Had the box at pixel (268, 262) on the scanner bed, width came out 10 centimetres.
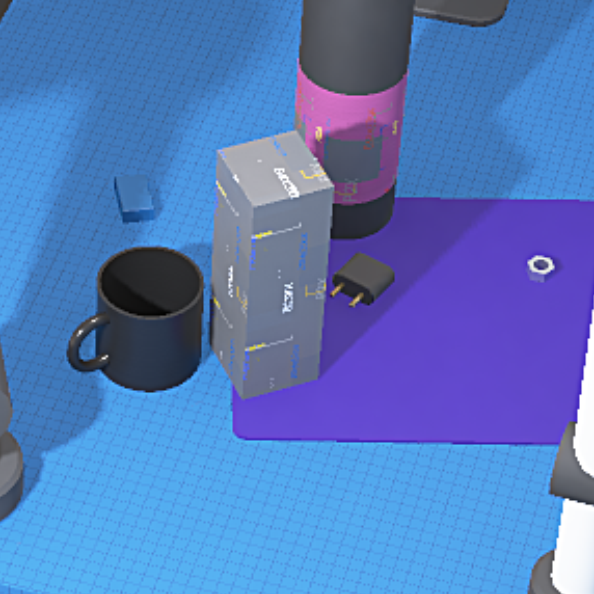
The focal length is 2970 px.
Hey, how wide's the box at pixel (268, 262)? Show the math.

Physical span = 10.0 cm (from the question)
Answer: 10.0 cm
